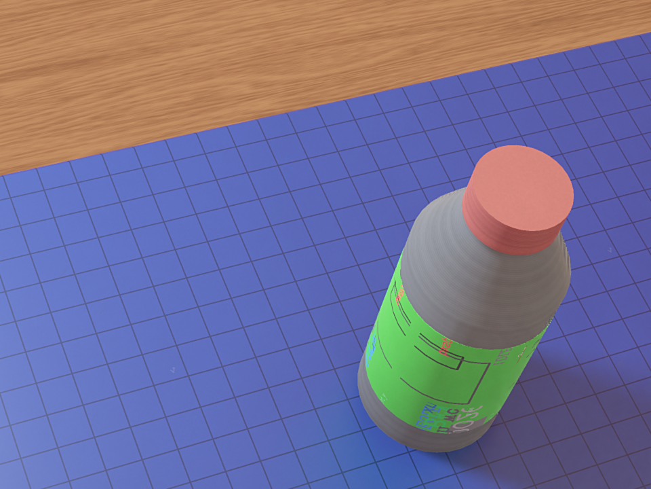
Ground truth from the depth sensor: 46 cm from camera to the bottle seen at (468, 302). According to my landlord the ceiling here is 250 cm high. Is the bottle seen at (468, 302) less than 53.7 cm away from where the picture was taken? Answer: Yes.
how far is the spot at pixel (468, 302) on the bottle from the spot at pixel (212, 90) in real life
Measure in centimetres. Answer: 123.2 cm.
